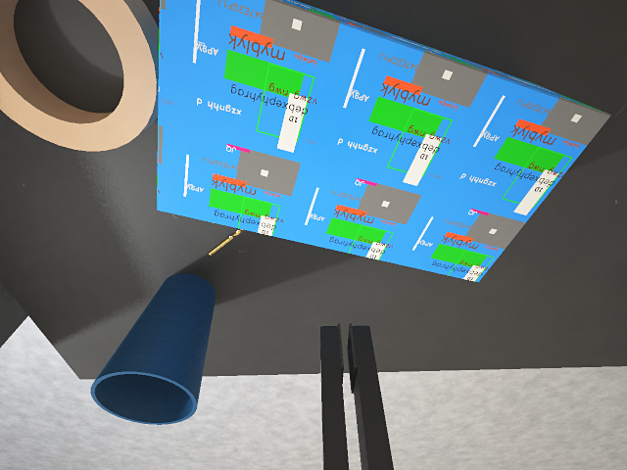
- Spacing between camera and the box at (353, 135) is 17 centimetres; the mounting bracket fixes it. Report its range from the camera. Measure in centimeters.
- It's 17 cm.
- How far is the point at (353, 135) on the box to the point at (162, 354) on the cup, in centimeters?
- It comes to 20.9 cm.
